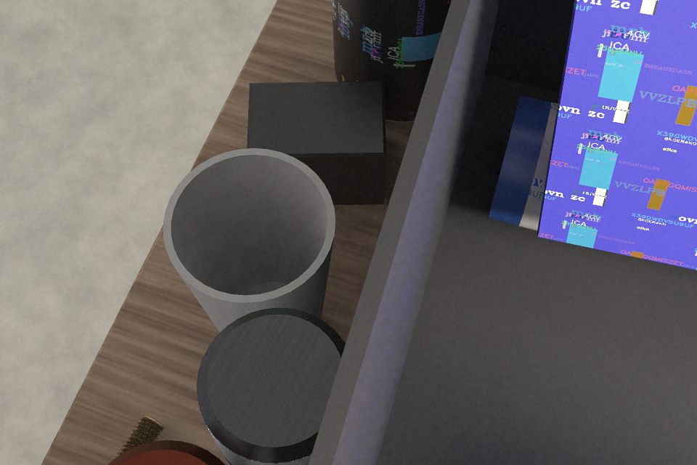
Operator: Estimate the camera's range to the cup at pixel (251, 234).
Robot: 0.433 m
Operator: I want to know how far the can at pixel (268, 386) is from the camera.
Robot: 0.316 m
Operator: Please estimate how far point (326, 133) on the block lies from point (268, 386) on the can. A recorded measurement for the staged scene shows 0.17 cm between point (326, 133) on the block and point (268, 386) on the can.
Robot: That 0.17 cm doesn't fit this picture. I'd estimate 0.17 m.
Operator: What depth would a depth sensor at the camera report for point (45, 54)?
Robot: 1.515 m
